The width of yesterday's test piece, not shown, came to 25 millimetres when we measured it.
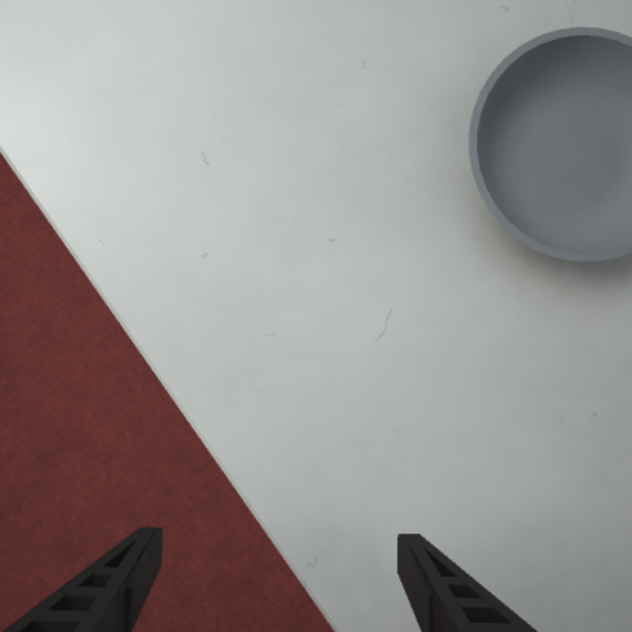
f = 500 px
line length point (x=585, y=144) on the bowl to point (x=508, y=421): 111 millimetres
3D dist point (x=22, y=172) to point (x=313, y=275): 120 millimetres
